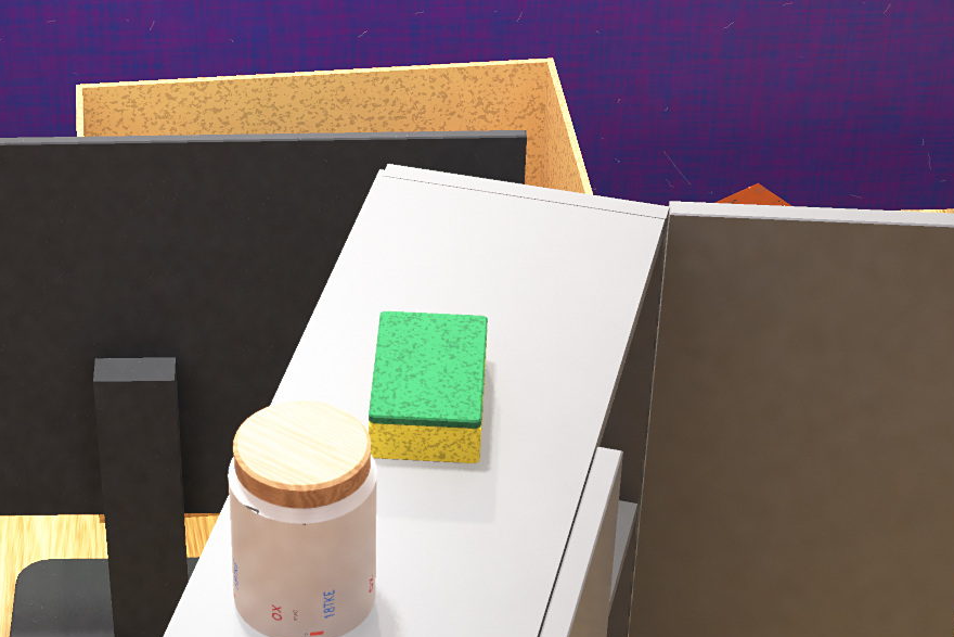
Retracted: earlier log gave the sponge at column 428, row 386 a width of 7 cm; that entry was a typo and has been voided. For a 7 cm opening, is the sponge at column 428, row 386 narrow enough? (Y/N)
Y.

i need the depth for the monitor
Around 174 cm.

